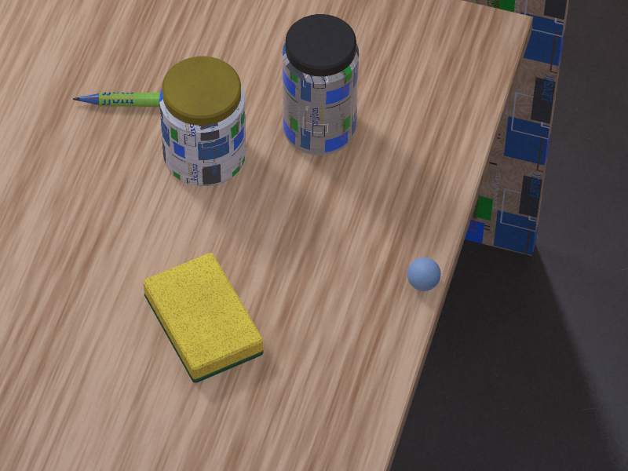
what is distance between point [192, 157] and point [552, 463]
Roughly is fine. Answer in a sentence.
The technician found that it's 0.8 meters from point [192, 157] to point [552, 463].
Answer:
Going straight from point [192, 157] to point [552, 463] covers 0.8 meters.
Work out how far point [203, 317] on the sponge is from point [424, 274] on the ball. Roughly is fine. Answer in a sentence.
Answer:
Measured in 3D, the distance from point [203, 317] on the sponge to point [424, 274] on the ball is 0.2 meters.
